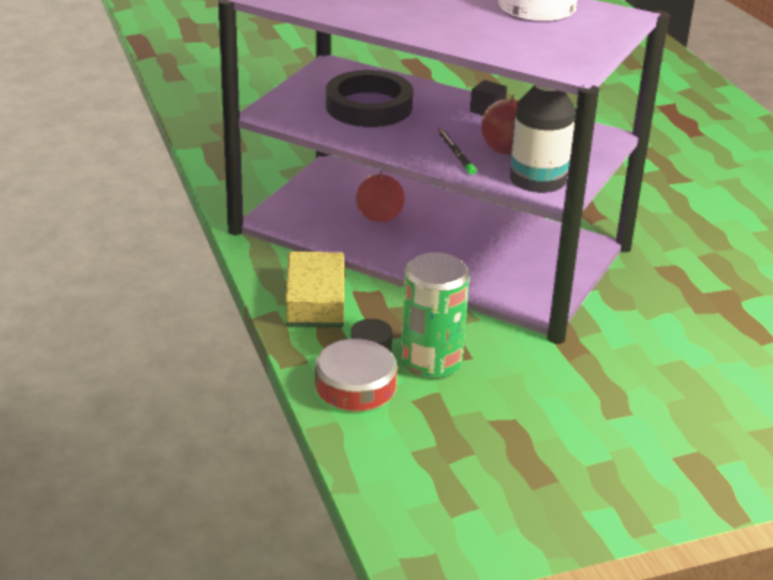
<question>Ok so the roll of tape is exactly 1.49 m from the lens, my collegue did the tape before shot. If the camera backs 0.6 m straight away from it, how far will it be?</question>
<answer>2.09 m</answer>
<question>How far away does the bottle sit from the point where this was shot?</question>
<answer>1.34 m</answer>
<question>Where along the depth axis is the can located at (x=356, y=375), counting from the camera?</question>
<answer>1.32 m</answer>
